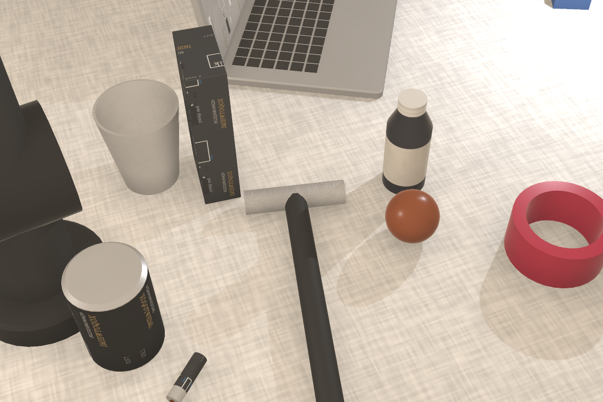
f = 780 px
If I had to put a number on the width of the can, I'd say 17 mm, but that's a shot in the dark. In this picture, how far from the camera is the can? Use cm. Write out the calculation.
True size ≈ 7.1 cm
Edge pixels: (76, 323), (153, 290)
Size in pixels = √((153 - 76)² + (323 - 290)²) = 84 px
Distance = focal length · true size / size in pixels = 780 · 7.1 / 84 = 65.9 cm
